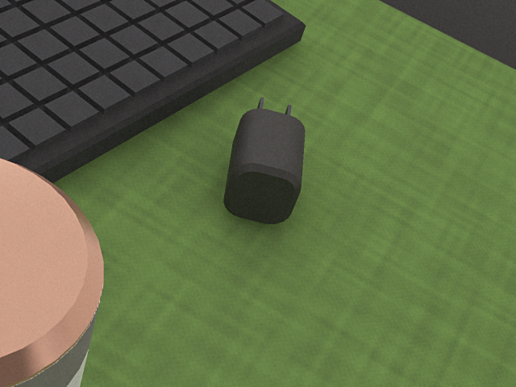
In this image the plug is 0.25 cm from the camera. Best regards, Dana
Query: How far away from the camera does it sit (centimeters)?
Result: About 37 cm, going by the photo. Is 0.25 cm a typo?
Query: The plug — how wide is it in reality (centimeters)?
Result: 3.2 cm.
